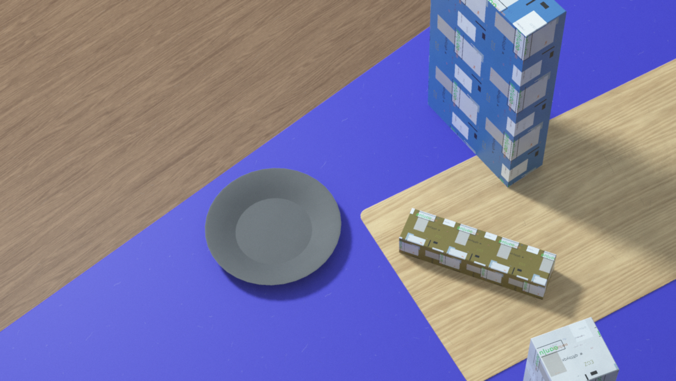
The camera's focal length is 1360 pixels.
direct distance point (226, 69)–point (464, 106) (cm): 126
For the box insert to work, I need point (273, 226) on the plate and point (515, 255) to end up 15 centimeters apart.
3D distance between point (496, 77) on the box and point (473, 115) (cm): 12
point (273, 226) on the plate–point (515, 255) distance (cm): 32
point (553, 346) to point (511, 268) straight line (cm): 24
